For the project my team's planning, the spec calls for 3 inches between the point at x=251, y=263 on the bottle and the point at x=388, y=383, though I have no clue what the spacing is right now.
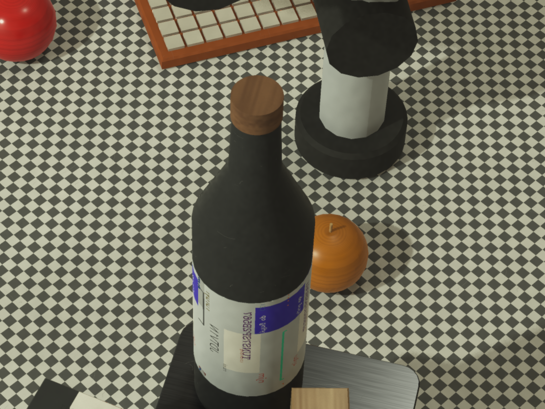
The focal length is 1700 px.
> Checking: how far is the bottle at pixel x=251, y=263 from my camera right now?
40.1 inches.
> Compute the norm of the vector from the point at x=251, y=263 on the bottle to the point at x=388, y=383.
8.5 inches.
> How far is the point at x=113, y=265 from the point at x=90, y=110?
7 inches.
